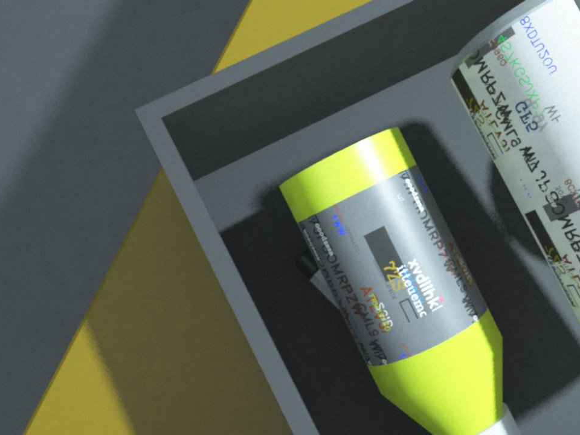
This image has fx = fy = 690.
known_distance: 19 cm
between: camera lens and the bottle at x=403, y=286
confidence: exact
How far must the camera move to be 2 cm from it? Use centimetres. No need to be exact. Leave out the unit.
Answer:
17
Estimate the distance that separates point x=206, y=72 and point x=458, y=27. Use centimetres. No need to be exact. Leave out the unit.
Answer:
70
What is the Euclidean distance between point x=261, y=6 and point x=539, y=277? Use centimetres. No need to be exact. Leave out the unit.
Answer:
15
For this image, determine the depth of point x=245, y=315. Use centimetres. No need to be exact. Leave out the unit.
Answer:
18
